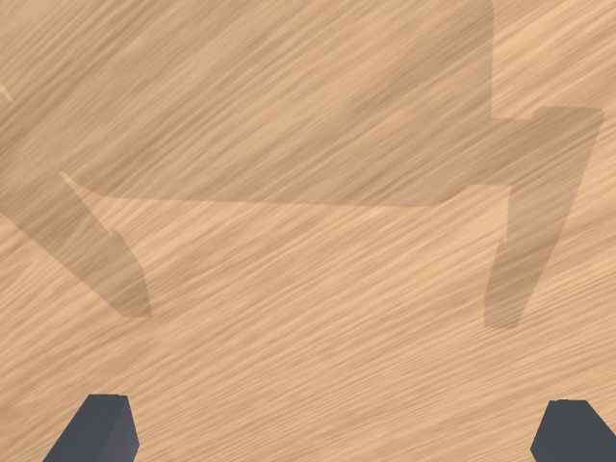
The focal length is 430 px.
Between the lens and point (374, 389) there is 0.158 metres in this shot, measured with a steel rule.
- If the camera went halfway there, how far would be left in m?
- That comes to 0.079 m.
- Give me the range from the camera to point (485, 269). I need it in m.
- Depth: 0.132 m.
